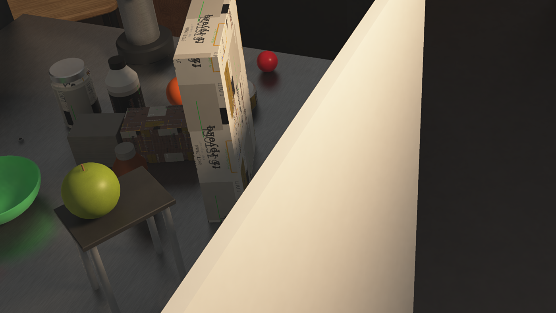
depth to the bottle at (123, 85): 1.284 metres
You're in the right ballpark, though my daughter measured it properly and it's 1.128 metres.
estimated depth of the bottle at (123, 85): 1.128 metres
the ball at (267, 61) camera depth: 1.24 metres
